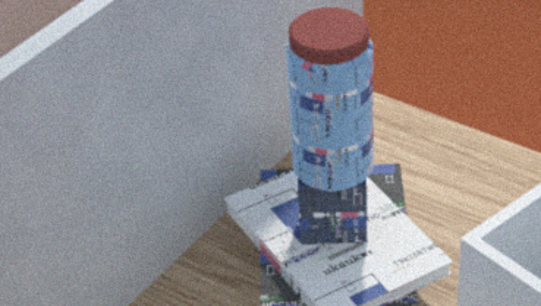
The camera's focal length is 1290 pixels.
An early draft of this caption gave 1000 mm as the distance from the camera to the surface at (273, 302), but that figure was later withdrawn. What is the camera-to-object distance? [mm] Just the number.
1140
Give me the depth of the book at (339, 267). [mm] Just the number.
1148
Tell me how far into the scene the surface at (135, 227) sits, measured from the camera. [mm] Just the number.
1164
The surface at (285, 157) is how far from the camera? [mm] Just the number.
1350
